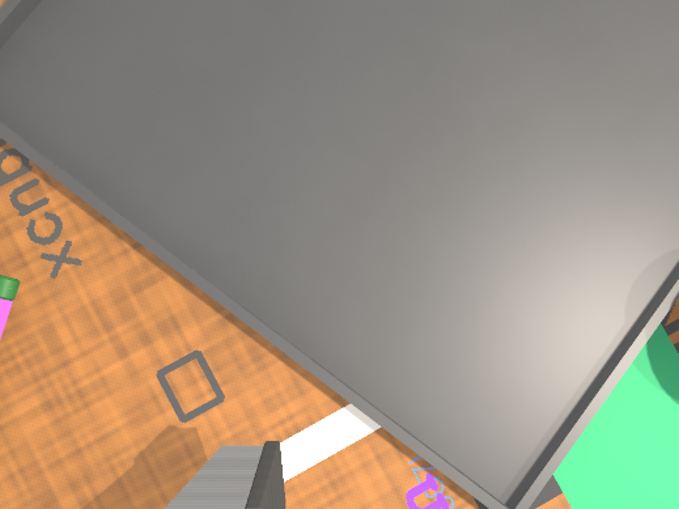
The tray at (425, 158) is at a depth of 34.2 centimeters.
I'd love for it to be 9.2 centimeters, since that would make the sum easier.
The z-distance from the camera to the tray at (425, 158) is 34.2 centimeters.
